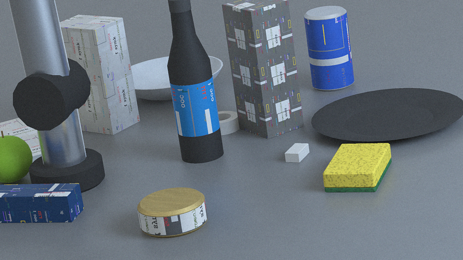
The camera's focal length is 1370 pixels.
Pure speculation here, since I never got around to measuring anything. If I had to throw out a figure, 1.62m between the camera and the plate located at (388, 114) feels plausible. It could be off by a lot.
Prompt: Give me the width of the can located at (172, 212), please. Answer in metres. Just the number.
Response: 0.08

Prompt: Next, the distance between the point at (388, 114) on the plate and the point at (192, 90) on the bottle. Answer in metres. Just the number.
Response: 0.3

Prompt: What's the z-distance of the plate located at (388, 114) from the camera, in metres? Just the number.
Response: 1.98

